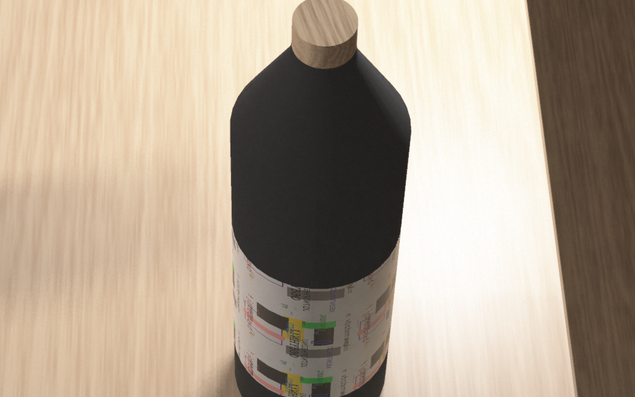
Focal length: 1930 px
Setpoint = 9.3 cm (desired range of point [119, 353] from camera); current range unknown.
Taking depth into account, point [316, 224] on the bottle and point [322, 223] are 0.3 cm apart.
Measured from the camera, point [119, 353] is 112.7 cm away.
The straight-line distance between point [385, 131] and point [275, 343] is 16.7 cm.
